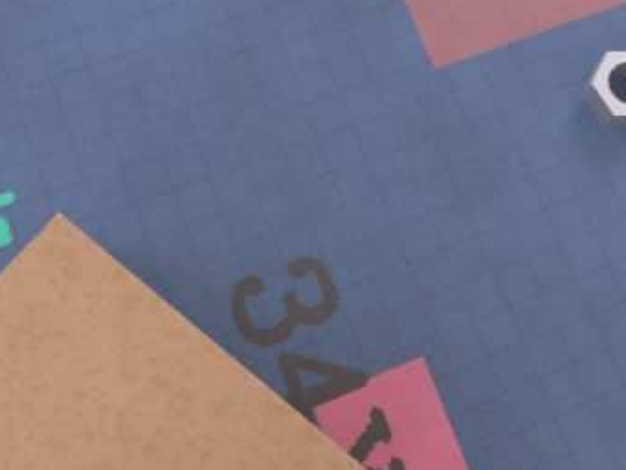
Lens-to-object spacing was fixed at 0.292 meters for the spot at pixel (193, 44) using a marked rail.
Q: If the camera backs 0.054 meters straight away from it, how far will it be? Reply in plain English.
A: That would be 0.346 meters.
